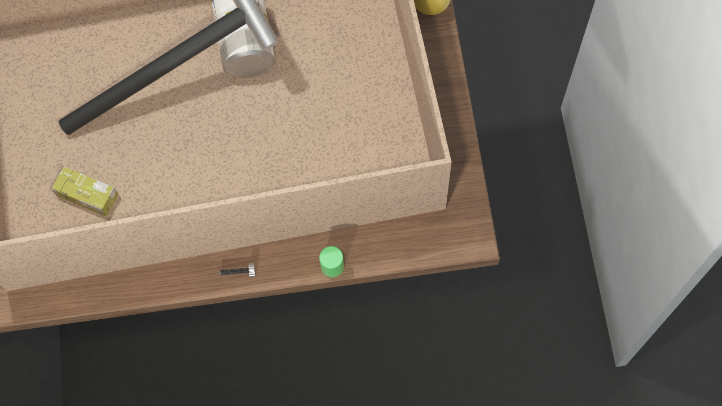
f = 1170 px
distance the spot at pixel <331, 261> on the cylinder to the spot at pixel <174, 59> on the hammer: 0.35 m
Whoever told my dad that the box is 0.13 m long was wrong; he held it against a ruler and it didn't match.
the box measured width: 0.04 m
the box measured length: 0.08 m
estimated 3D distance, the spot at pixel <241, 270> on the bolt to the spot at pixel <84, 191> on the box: 0.24 m
